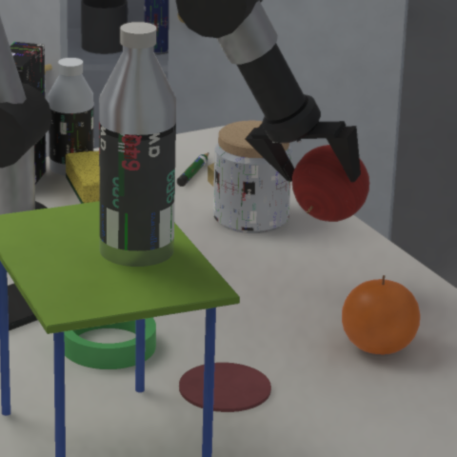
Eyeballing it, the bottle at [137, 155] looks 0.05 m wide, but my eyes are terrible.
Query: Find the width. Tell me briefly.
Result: 0.06 m
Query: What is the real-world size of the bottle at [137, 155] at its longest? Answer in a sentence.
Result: I'd put the bottle at [137, 155] at 0.21 m.
